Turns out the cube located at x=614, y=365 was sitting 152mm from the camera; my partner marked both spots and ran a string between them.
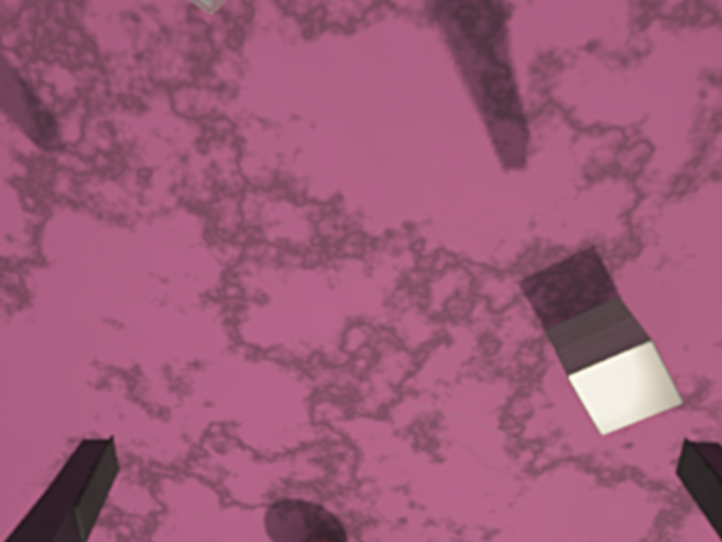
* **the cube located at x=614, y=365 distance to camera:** 152mm.
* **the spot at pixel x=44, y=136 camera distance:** 149mm.
